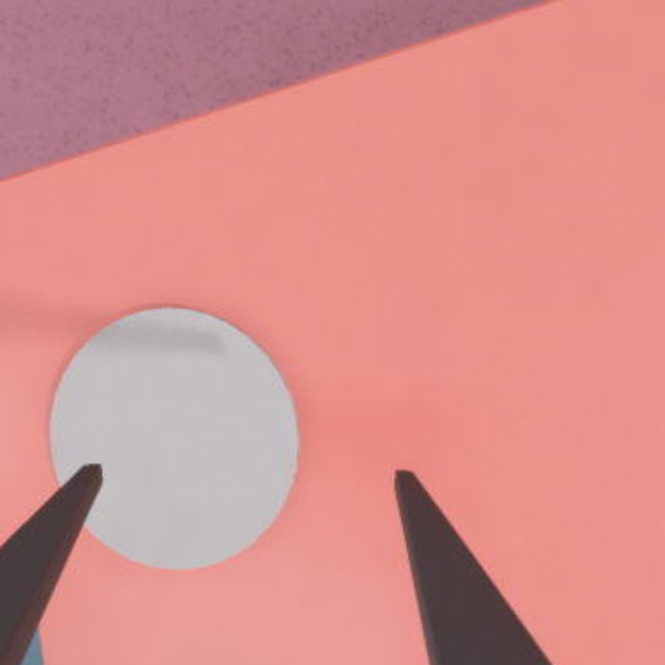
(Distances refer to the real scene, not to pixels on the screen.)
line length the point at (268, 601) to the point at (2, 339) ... 135 millimetres
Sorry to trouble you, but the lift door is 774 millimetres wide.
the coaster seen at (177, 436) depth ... 232 millimetres
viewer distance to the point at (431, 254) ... 222 millimetres
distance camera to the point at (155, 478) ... 234 millimetres
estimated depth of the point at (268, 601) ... 236 millimetres
